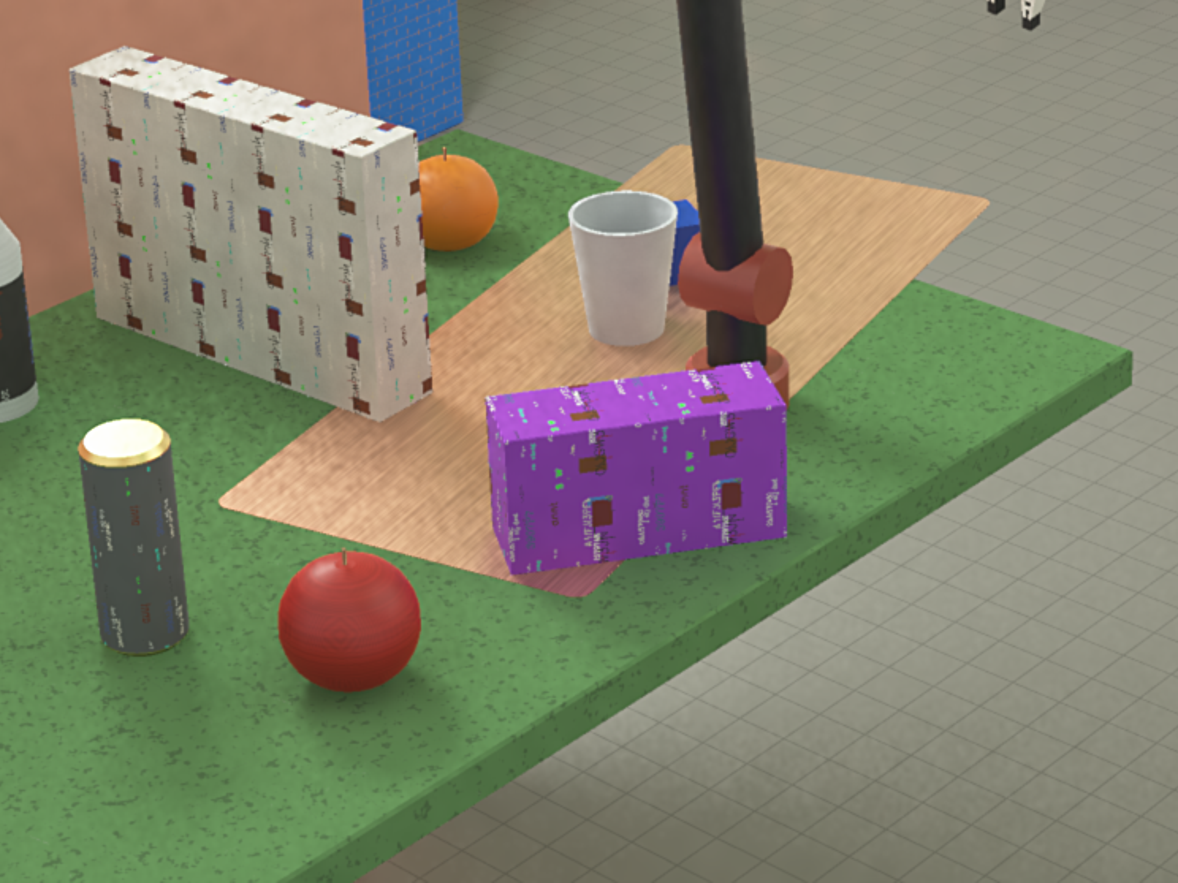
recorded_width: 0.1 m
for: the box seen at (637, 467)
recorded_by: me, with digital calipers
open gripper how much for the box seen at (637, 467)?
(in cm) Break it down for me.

Actual size ≈ 10.0 cm (as stated)
Answer: 10.0 cm
